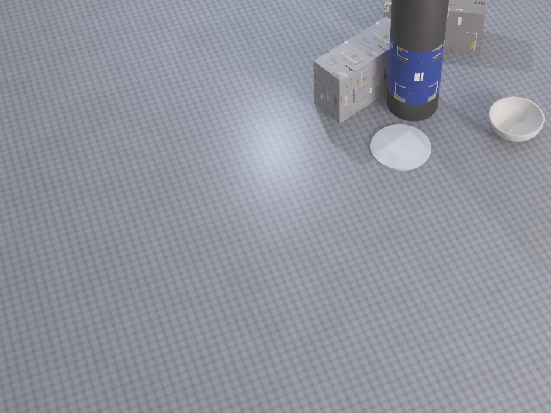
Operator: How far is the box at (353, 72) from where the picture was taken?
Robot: 1.61 meters
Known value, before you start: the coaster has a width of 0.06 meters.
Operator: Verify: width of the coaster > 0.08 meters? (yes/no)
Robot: No
